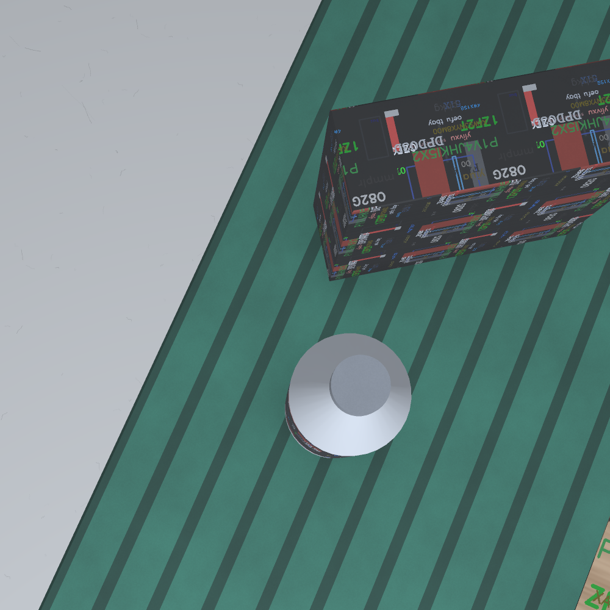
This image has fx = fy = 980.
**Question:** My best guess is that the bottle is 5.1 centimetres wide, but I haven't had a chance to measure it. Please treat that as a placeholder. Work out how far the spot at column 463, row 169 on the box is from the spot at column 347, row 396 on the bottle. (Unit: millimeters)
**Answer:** ~137 millimeters

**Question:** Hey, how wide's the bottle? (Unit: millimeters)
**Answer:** ~69 millimeters

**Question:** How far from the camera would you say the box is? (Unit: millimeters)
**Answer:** ~518 millimeters

